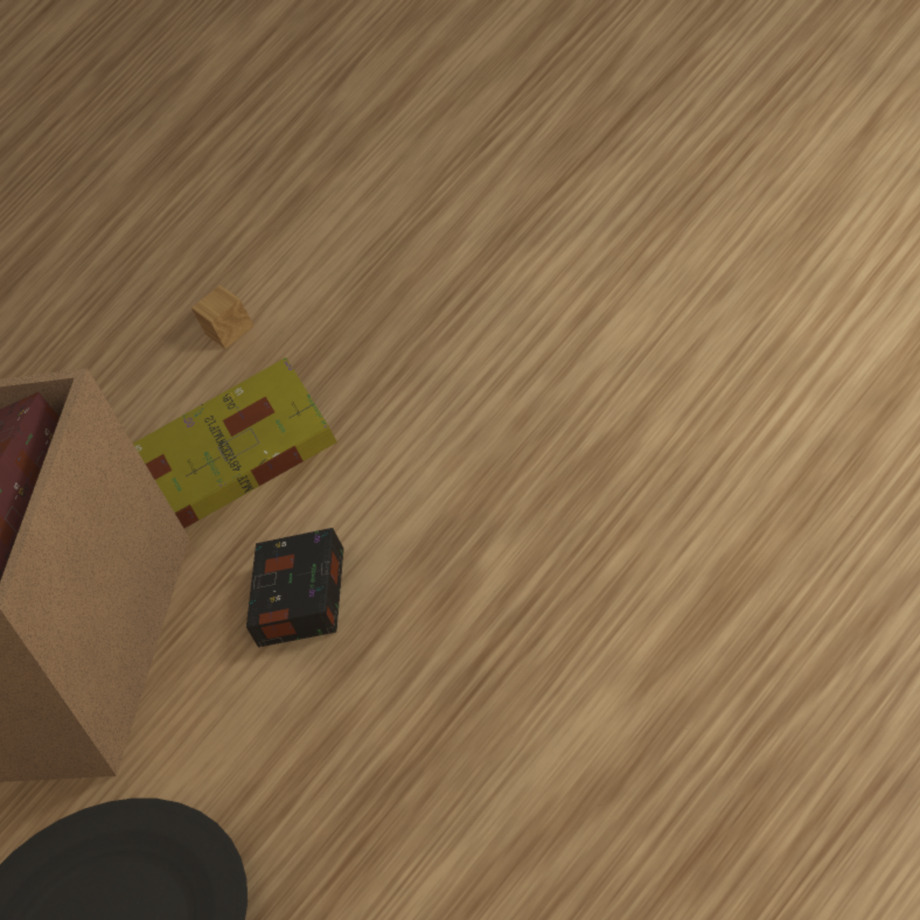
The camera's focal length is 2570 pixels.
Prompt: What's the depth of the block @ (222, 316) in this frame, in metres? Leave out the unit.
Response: 2.43

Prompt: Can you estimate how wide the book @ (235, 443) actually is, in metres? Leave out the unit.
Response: 0.16

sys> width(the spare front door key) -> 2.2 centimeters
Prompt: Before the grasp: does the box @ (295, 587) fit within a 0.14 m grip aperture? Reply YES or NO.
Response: YES

